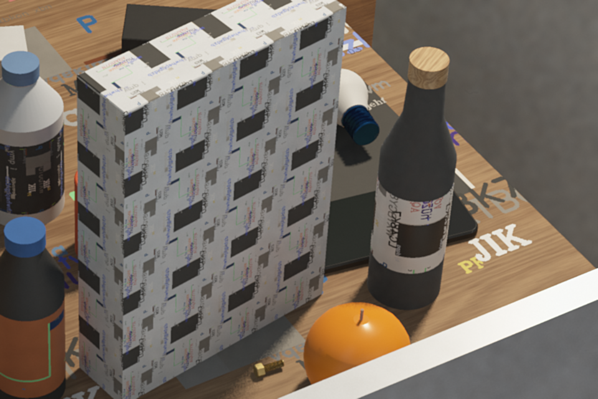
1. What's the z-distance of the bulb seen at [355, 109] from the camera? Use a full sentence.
Seen from the camera, the bulb seen at [355, 109] lies at a depth of 203 cm.
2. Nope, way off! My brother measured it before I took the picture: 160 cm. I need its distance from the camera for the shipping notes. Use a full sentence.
The camera sees the bulb seen at [355, 109] at a depth of 160 cm.
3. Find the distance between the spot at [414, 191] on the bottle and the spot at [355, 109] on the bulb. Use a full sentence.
The straight-line distance between the spot at [414, 191] on the bottle and the spot at [355, 109] on the bulb is 18 cm.
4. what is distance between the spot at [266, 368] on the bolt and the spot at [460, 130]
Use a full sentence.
From the spot at [266, 368] on the bolt to the spot at [460, 130] it is 56 cm.
